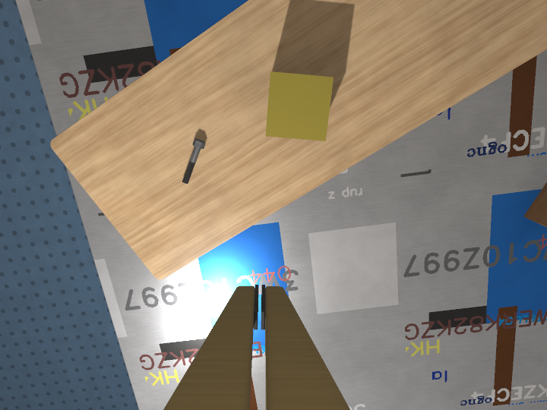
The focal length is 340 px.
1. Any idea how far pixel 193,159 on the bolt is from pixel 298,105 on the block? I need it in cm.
14.5 cm
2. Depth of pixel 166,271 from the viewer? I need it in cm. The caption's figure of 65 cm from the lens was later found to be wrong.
45.5 cm
